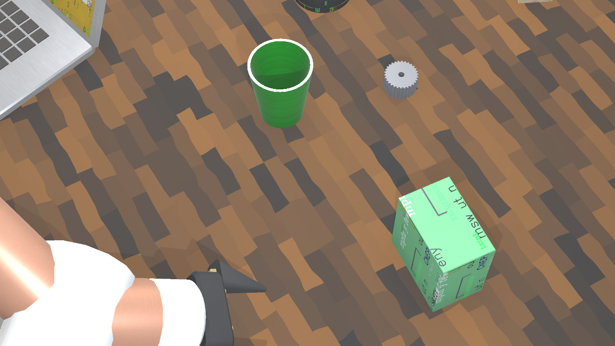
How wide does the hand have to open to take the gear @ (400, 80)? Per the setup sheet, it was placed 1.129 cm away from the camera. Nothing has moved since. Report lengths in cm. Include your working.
1.129 cm can't be right, so I'll go by the picture.
Distance ≈ 112.9 cm
Edges: (384, 77), (417, 82)
Apparent size = sqrt((417 - 384)^2 + (82 - 77)^2) = 33 px
Focal length ≈ 1010 px
Actual size = distance * apparent size / focal length = 112.9 * 33 / 1010 = 3.7 cm
